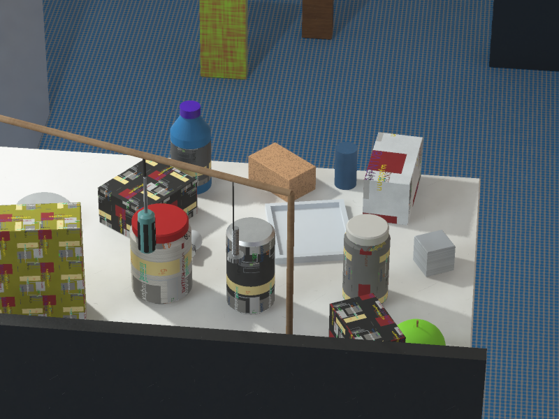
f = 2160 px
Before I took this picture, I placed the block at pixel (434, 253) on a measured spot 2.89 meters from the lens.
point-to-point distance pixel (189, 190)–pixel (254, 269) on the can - 0.24 meters.
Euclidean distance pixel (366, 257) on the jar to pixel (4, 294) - 0.47 meters.
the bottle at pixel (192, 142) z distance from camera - 3.01 meters.
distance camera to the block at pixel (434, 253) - 2.89 meters.
